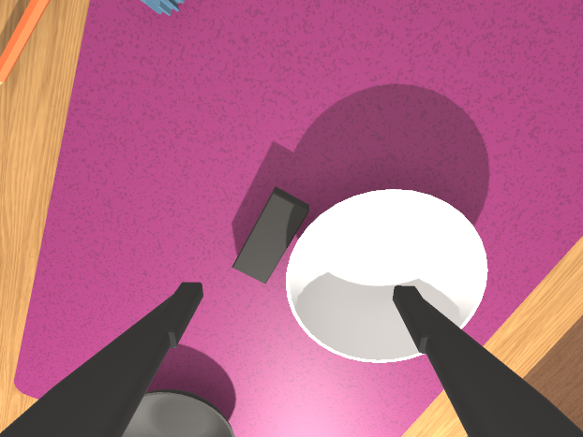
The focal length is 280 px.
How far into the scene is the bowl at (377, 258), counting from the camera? 0.253 m
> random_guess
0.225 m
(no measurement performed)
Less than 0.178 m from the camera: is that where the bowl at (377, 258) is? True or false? false
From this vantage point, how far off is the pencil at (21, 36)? 0.208 m
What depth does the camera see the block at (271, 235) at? 0.233 m
